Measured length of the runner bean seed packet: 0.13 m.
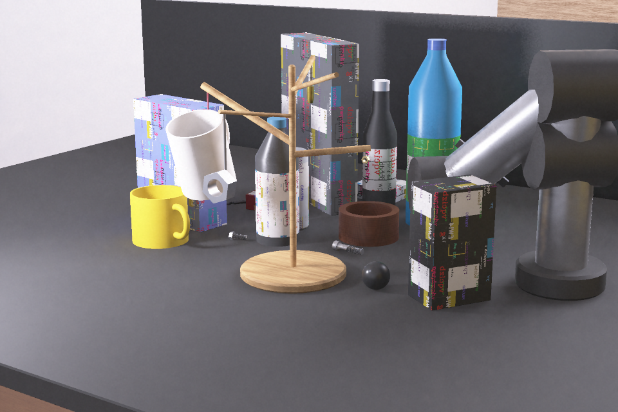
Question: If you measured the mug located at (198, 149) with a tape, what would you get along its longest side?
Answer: 0.13 m

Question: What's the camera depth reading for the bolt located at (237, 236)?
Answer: 1.61 m

